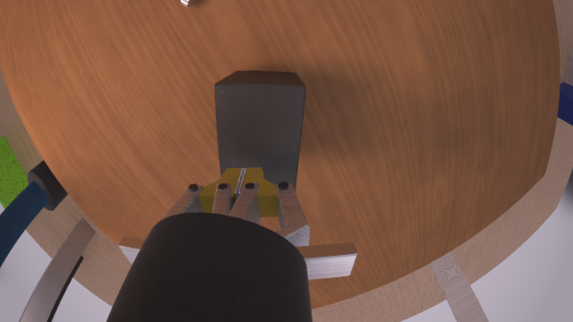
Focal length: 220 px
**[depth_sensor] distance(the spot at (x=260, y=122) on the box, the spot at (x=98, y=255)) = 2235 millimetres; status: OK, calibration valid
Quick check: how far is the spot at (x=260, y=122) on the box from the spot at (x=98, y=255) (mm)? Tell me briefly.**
2235 mm

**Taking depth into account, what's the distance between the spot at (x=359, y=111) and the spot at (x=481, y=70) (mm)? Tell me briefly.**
150 mm

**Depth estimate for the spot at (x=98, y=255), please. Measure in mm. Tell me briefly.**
Depth: 1302 mm.

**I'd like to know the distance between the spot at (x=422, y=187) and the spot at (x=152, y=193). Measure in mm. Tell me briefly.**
It comes to 294 mm.

